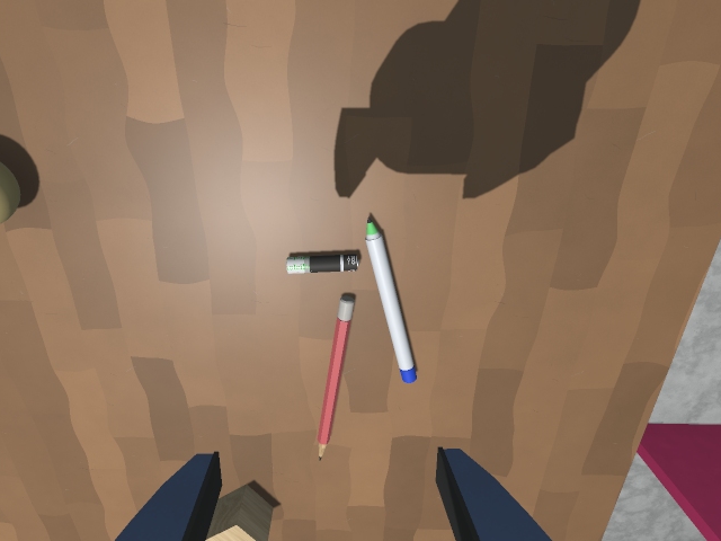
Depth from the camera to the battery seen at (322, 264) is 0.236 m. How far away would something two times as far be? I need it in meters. 0.472 m.
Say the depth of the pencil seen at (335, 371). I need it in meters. 0.268 m.
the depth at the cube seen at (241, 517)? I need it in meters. 0.298 m.
